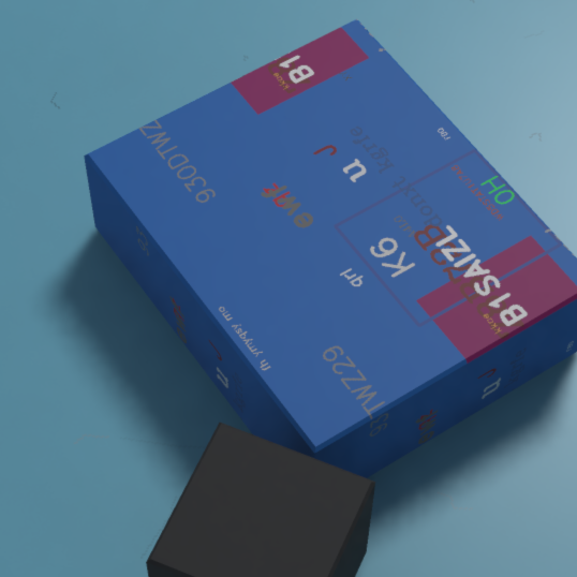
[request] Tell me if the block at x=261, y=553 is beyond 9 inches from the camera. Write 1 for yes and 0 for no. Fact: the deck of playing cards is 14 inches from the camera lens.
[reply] 1
